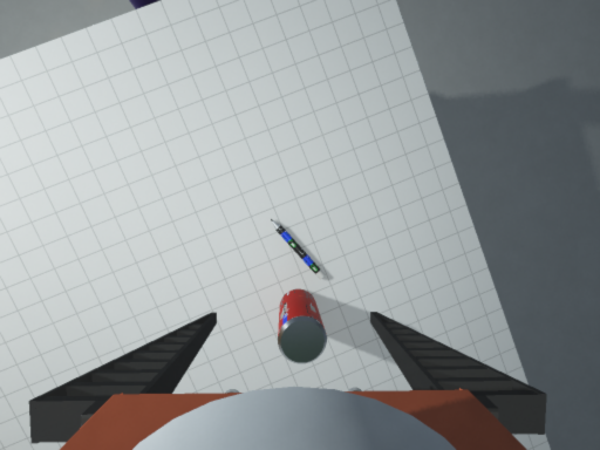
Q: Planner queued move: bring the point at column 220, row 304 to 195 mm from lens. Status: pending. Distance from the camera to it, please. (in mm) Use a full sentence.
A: Relative to the camera, the point at column 220, row 304 sits at a depth of 440 mm.
